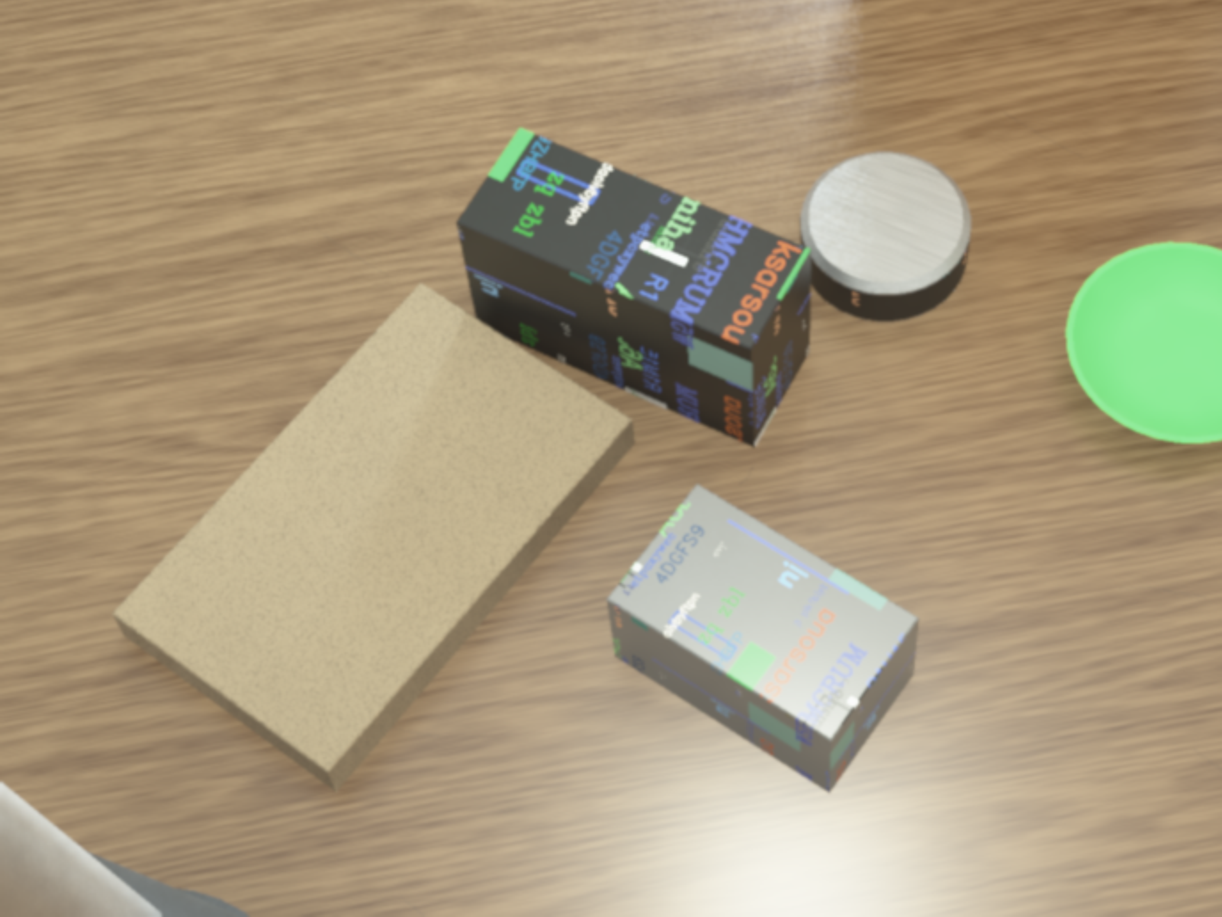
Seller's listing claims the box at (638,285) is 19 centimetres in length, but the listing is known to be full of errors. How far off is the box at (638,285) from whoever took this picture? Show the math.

Actual size ≈ 18.3 cm
Endpoints: (466, 209), (806, 358)
Size in the image = √((806 - 466)² + (358 - 209)²) = 371 px
Focal length ≈ 2600 px
Depth = focal length × actual size / size in the image = 2600 × 18.3 / 371 = 128.2 cm
